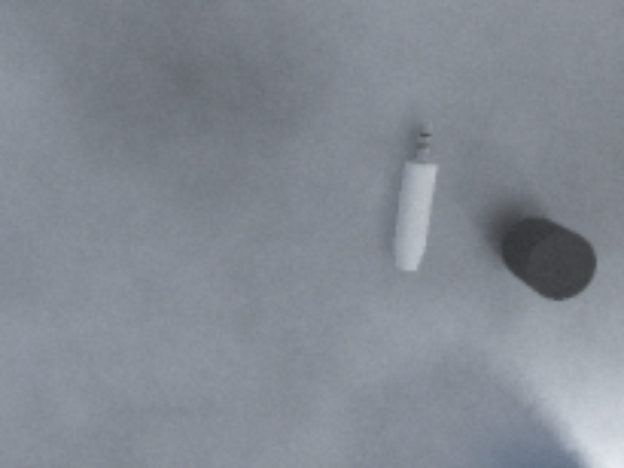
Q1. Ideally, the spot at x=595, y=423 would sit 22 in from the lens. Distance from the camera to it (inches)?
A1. 12.8

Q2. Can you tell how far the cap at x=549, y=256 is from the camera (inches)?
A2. 11.2

